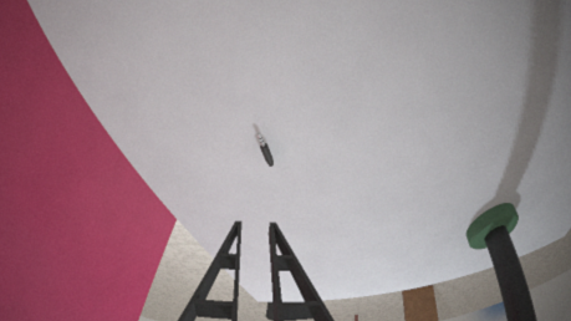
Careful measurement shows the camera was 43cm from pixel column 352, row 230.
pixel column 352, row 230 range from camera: 43cm
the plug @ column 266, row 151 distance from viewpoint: 31.1cm
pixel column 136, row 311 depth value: 74.6cm
